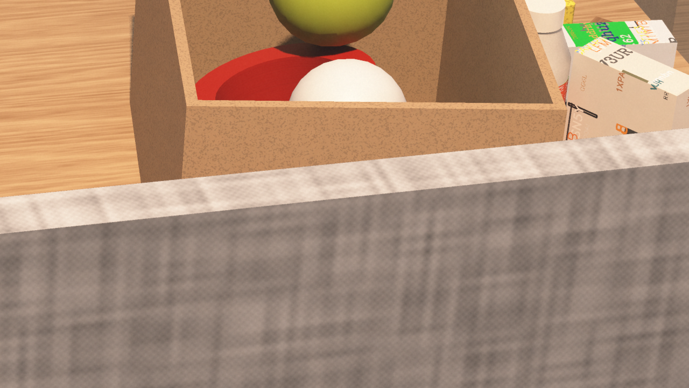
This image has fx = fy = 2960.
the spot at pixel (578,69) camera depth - 5.8 feet.
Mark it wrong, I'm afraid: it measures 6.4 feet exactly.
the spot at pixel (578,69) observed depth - 6.4 feet.
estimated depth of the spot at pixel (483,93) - 6.2 feet.
